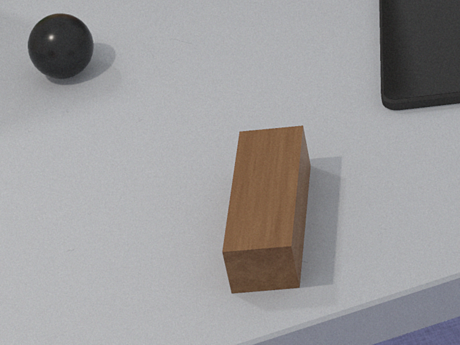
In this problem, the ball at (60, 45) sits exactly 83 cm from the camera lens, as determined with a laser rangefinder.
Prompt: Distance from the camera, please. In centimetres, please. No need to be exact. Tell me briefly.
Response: Relative to the camera, the ball at (60, 45) sits at a depth of 83 cm.

